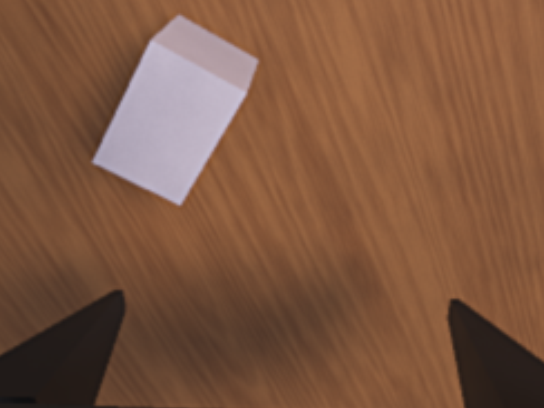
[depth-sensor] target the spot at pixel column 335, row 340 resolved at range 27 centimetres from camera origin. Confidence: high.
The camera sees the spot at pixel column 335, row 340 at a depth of 27 centimetres.
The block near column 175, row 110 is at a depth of 16.8 centimetres.
